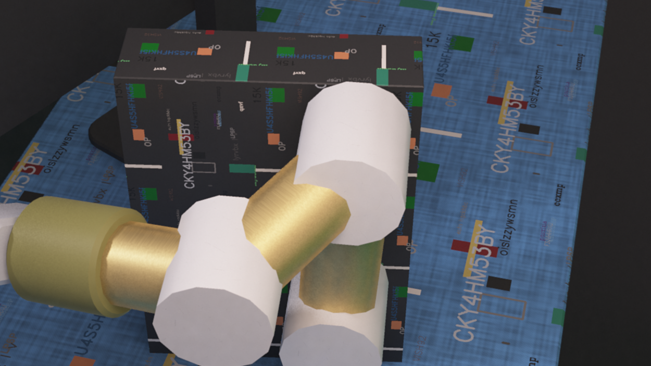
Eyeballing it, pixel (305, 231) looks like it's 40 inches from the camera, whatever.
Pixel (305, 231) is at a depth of 27.8 inches.
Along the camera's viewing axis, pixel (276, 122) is 31.7 inches out.
